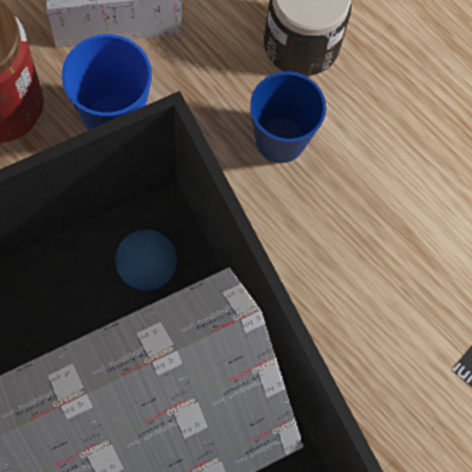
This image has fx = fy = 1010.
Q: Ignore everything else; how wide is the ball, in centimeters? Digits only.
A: 5.4
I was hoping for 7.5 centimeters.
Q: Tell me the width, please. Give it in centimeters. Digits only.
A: 5.4
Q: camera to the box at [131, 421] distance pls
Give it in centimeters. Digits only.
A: 70.6
